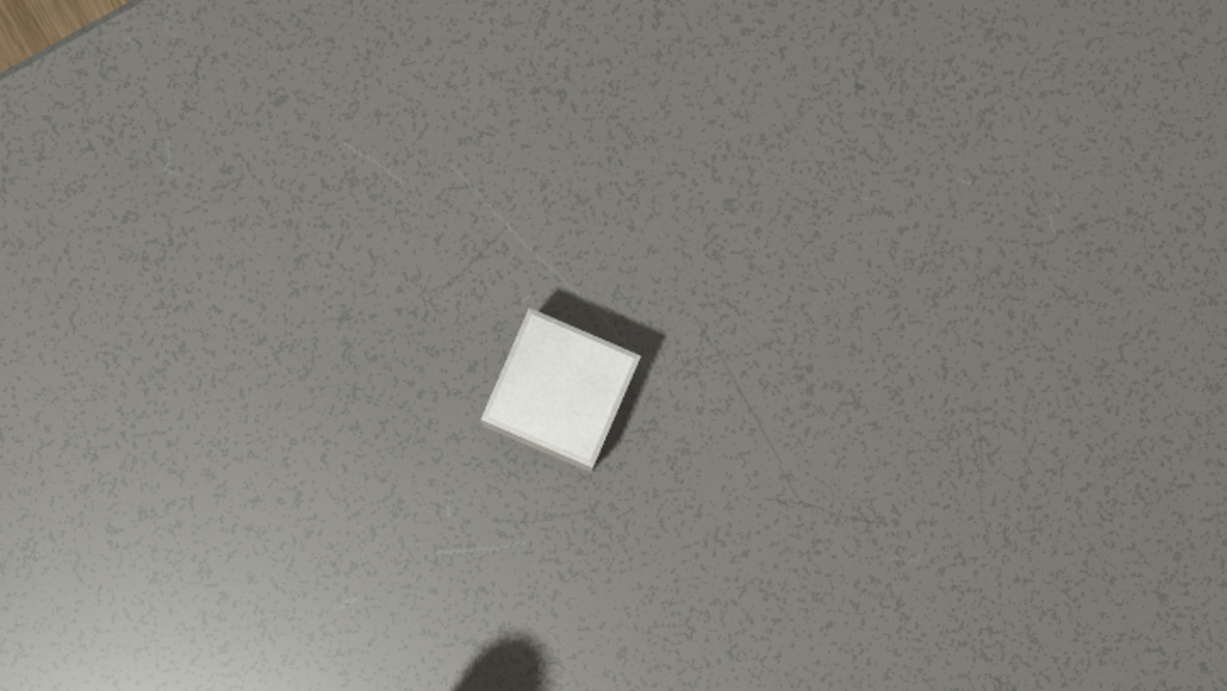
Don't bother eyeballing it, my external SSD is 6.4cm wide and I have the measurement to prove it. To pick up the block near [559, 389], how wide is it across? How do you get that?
Depth ≈ 44.0 cm
Edge pixels: (505, 366), (614, 413)
Size in pixels = √((614 - 505)² + (413 - 366)²) = 119 px
Focal length ≈ 2310 px
True size = depth × size in pixels / focal length = 44.0 × 119 / 2310 = 2.3 cm
